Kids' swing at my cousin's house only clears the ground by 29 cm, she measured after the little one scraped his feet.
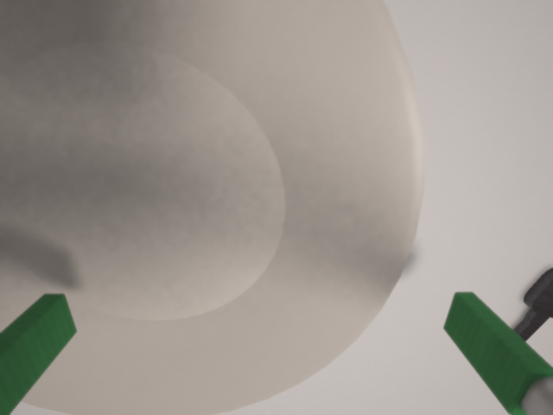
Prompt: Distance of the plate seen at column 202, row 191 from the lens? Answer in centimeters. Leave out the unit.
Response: 7.6

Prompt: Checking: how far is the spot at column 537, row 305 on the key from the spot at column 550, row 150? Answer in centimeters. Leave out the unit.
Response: 5.9

